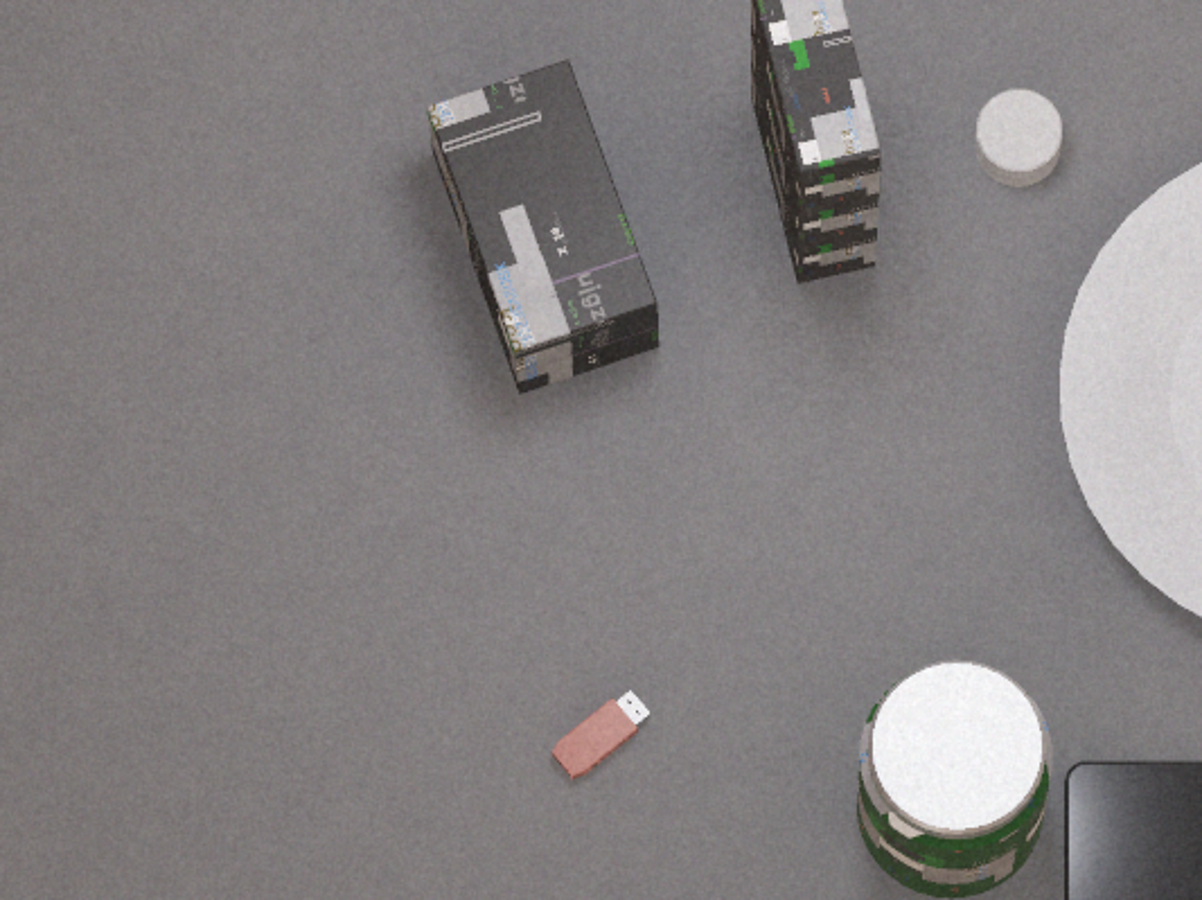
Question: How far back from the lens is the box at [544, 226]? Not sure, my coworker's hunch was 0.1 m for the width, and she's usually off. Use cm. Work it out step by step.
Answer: Actual size ~ 7.2 cm
Opposite edges: (471, 252), (619, 199)
Size in pixels = sqrt((619 - 471)**2 + (252 - 199)**2) = 157 px
Focal length ~ 8470 px
Distance from the camera = focal length * actual size / size in pixels = 8470 * 7.2 / 157 = 388.4 cm
